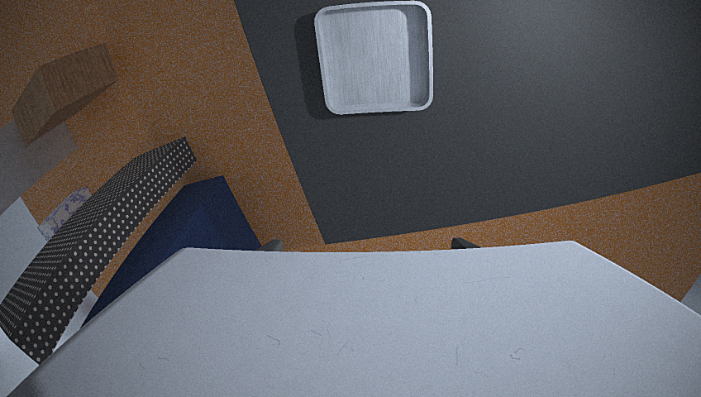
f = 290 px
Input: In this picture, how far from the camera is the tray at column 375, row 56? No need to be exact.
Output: 36 centimetres
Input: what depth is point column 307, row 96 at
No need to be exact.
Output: 40 centimetres
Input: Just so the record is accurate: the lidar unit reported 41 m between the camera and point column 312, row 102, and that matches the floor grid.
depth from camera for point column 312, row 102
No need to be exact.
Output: About 41 centimetres, going by the photo. Is 41 m a typo?
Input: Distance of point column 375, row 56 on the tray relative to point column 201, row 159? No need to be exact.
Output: 144 centimetres
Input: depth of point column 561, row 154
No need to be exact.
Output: 41 centimetres
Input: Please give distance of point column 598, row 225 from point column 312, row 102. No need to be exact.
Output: 217 centimetres
